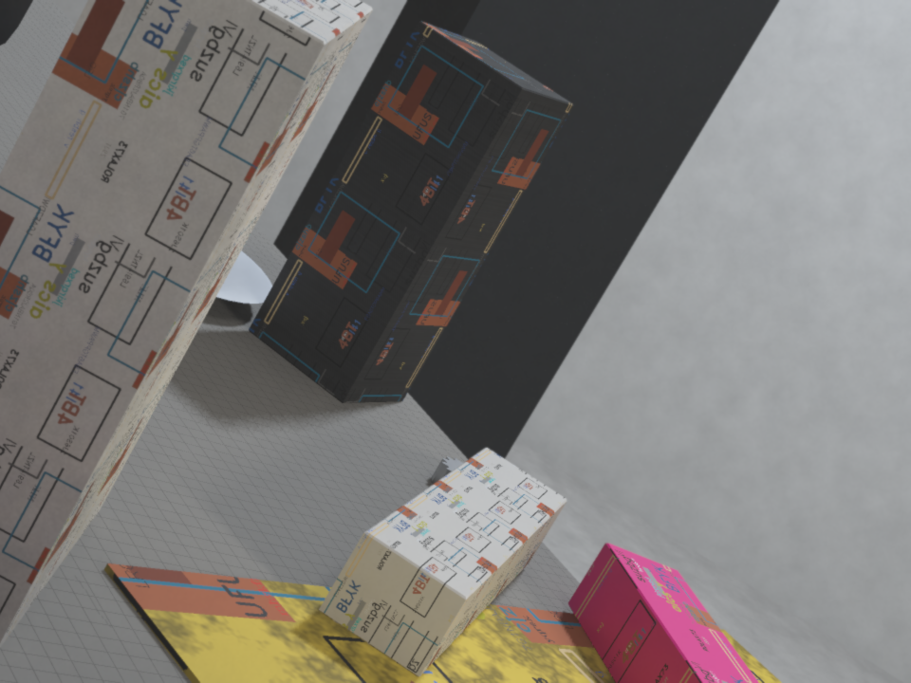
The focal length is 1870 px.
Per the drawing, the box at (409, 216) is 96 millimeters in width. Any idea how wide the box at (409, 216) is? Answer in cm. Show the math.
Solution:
True size ≈ 9.6 cm (your figure)
There's nothing to calculate: the width is 9.6 cm.
